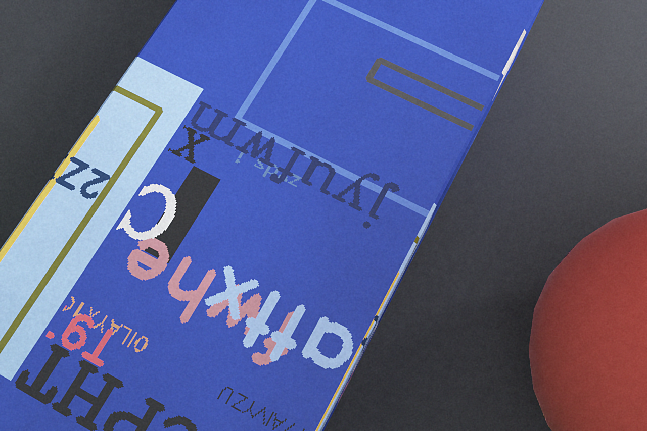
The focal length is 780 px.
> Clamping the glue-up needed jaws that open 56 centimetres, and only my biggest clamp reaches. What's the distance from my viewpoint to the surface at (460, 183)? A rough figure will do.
24 centimetres
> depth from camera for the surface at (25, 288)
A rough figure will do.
18 centimetres
